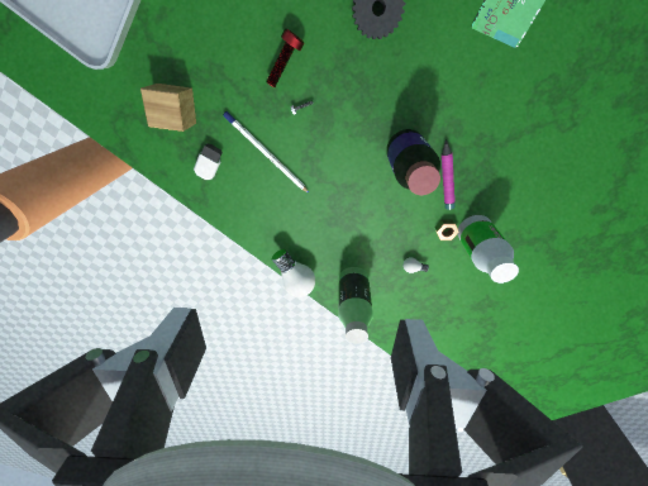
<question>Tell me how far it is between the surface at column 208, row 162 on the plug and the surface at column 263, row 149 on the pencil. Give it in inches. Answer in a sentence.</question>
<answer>I get 2.8 in.</answer>
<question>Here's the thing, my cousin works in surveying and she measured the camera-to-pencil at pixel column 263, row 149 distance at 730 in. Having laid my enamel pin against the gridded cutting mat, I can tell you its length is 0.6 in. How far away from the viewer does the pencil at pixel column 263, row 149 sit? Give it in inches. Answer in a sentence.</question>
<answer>That 730 in doesn't fit this picture. I'd estimate 14.7 in.</answer>
